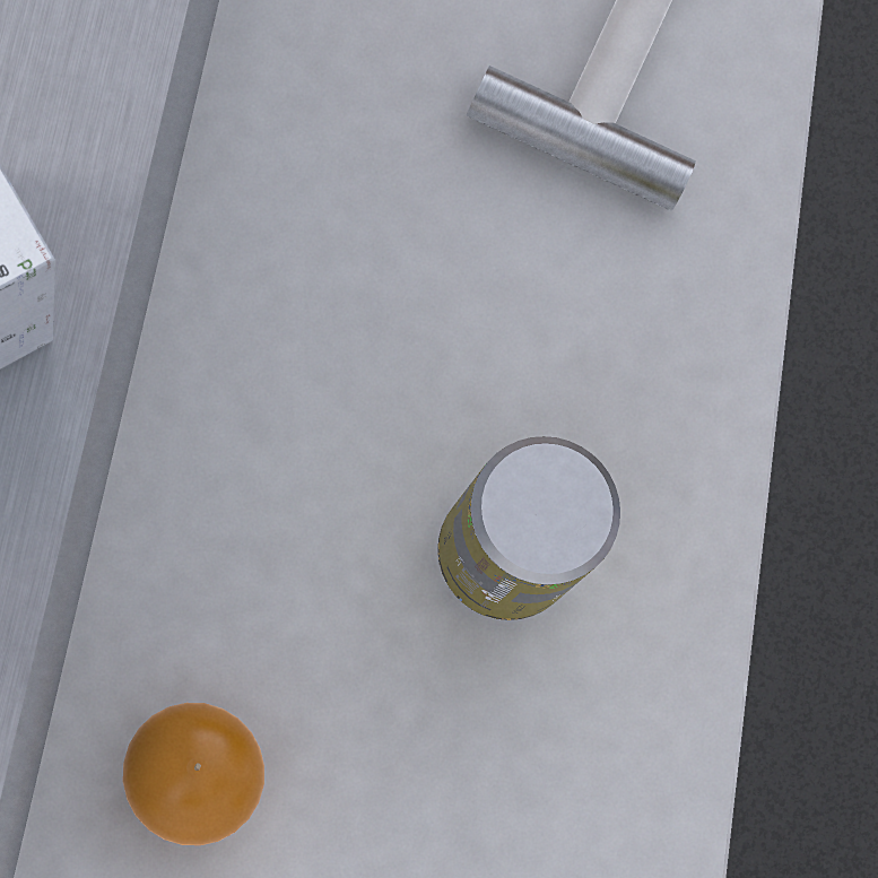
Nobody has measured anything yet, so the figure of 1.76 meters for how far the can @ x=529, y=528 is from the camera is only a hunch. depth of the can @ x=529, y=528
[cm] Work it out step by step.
True span ~ 6.3 cm
Opposite edges: (476, 477), (579, 580)
Apparent span = sqrt((579 - 476)**2 + (580 - 477)**2) = 146 px
Focal length ~ 3090 px
Distance = focal length * true span / apparent span = 3090 * 6.3 / 146 = 133.3 cm
